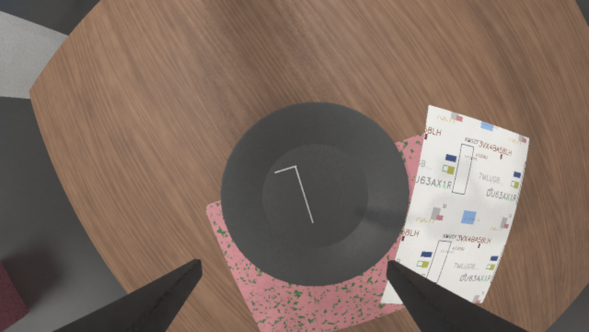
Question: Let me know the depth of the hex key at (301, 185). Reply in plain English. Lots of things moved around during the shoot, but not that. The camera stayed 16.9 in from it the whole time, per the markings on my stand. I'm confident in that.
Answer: The z-distance from the camera to the hex key at (301, 185) is 16.9 in.

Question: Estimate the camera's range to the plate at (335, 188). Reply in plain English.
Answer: Along the camera's viewing axis, the plate at (335, 188) is 17 in out.

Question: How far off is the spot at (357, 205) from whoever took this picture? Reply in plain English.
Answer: The distance from the camera to the spot at (357, 205) is 17 in.

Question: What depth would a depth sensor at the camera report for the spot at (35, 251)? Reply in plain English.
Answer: The range from the camera to the spot at (35, 251) is 53.4 in.

